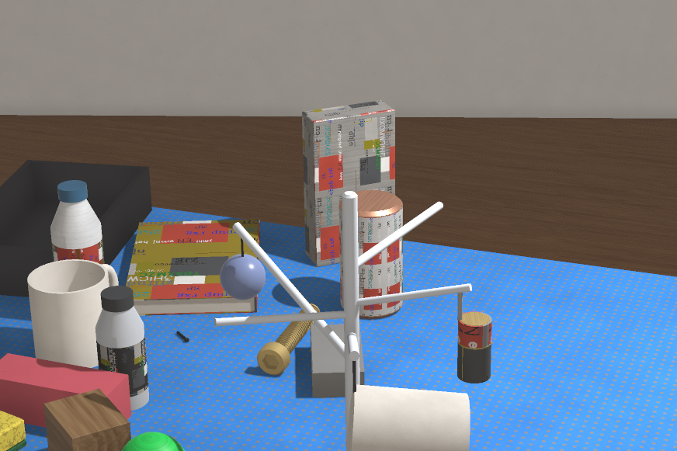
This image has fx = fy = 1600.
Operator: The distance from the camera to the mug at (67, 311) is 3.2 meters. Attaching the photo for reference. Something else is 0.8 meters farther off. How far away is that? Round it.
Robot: 4 meters
